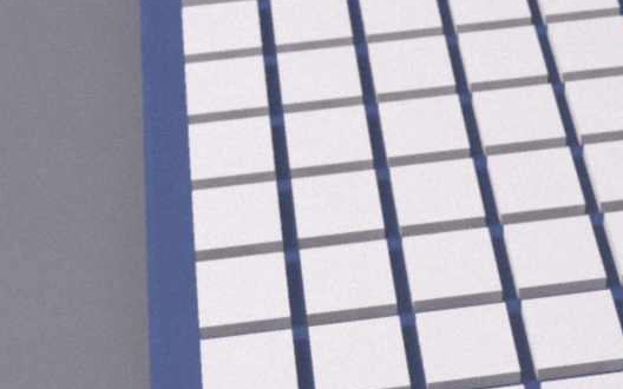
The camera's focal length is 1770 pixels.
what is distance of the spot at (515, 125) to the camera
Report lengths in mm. 346
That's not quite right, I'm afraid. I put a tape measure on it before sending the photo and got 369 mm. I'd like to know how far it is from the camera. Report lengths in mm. 369
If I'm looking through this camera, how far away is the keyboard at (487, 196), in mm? 359
